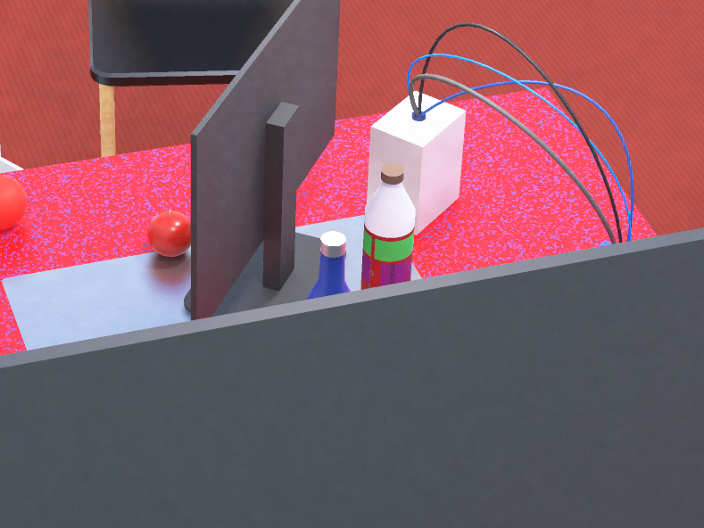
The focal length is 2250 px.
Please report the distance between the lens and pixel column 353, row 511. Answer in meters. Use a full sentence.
Measured from the camera, pixel column 353, row 511 is 2.59 m away.
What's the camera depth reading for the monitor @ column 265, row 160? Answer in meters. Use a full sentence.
The z-distance from the camera to the monitor @ column 265, row 160 is 2.96 m.
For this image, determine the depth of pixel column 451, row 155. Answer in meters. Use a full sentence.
Relative to the camera, pixel column 451, row 155 sits at a depth of 3.21 m.
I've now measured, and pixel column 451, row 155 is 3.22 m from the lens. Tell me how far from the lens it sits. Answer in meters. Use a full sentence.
Seen from the camera, pixel column 451, row 155 lies at a depth of 3.22 m.
